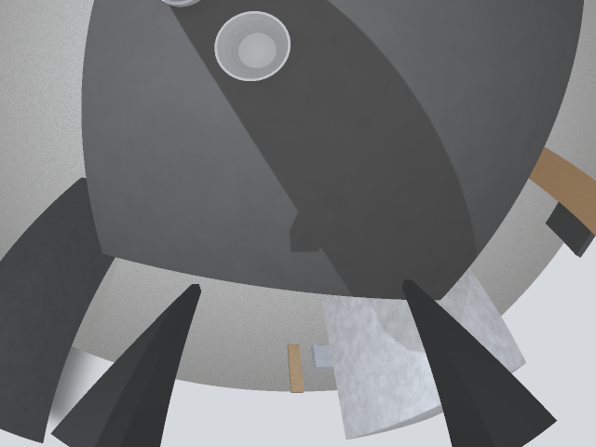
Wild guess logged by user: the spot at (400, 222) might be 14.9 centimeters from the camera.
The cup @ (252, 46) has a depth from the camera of 29.6 centimeters.
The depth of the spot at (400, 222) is 51.9 centimeters.
